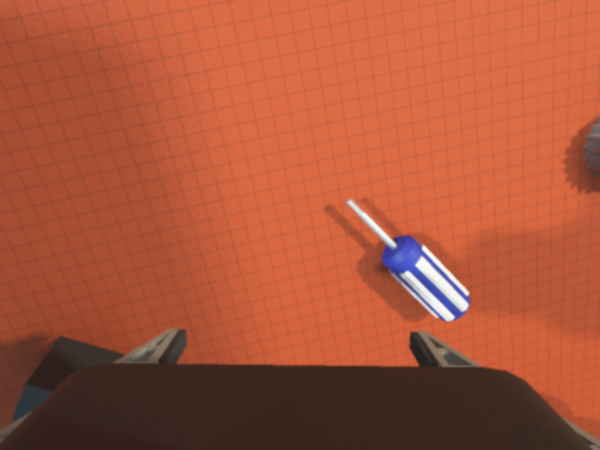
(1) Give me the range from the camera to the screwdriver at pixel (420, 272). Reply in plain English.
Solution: 20.6 centimetres, roughly.
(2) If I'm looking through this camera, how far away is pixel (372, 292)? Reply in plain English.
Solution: About 23.1 centimetres.
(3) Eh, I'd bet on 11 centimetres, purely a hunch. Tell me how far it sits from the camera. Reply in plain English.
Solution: Approximately 23.1 centimetres.
